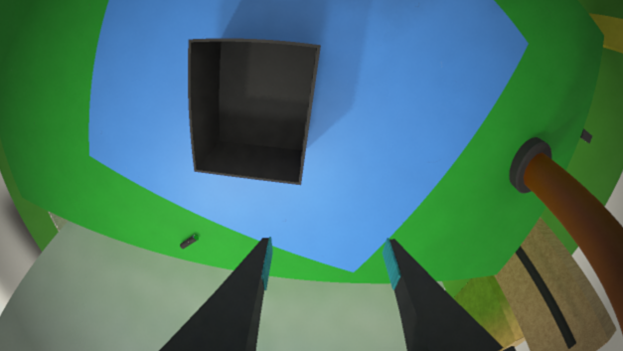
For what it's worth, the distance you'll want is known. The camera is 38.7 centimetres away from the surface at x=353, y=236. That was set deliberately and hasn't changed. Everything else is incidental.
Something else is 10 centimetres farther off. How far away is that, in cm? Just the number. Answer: 48.7
